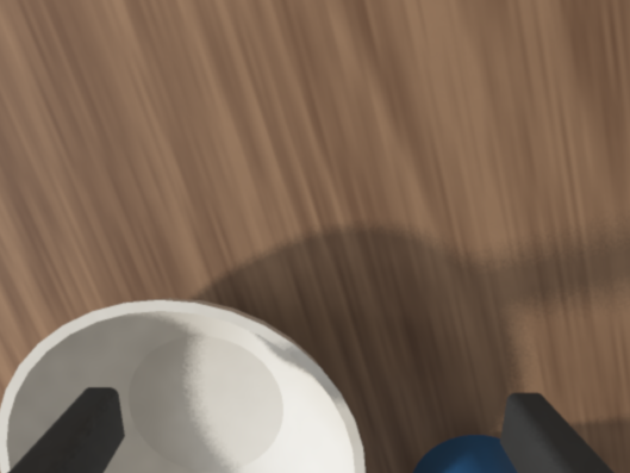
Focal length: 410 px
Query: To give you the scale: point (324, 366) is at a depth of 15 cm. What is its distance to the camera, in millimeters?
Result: 150 mm
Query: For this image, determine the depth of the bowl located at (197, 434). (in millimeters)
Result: 153 mm
